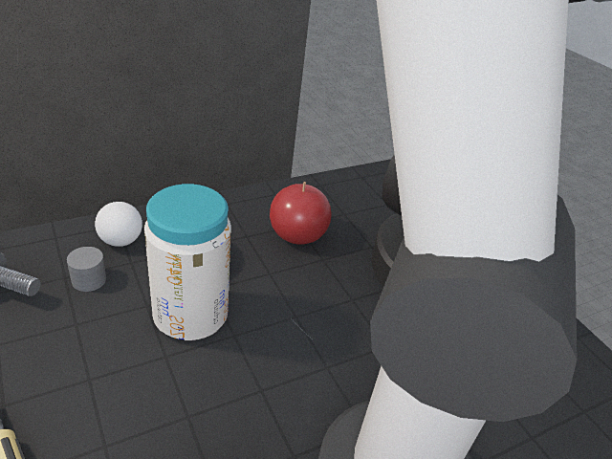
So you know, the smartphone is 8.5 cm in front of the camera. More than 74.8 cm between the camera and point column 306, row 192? No
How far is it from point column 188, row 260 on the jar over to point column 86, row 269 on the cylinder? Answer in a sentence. In the real scene, point column 188, row 260 on the jar and point column 86, row 269 on the cylinder are separated by 12.9 cm, point to point.
